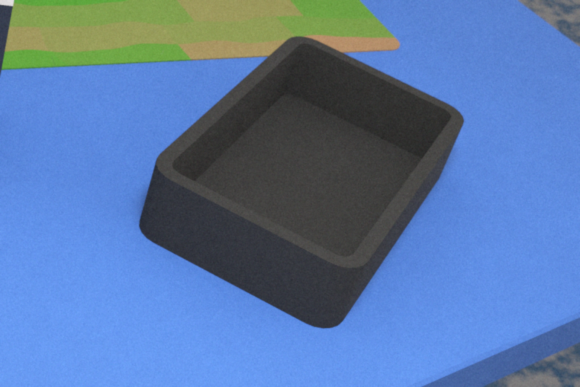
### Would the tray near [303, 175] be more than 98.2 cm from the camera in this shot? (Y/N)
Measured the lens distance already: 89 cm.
N

